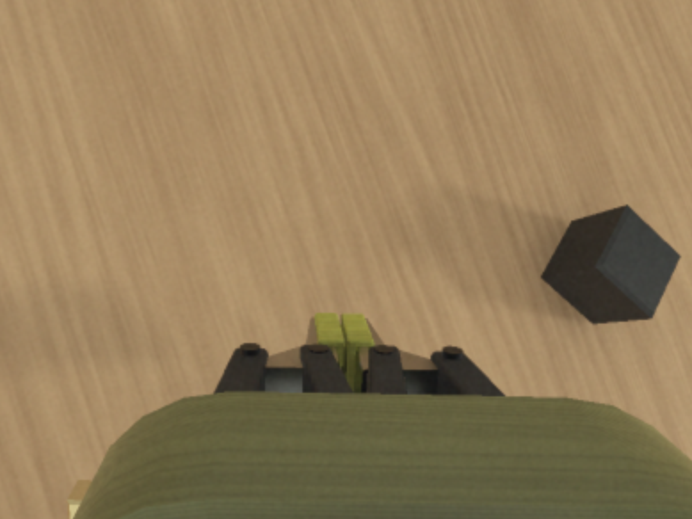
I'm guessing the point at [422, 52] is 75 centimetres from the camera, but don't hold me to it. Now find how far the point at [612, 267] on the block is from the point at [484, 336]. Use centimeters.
5 centimetres
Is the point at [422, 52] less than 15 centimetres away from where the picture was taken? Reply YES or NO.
NO
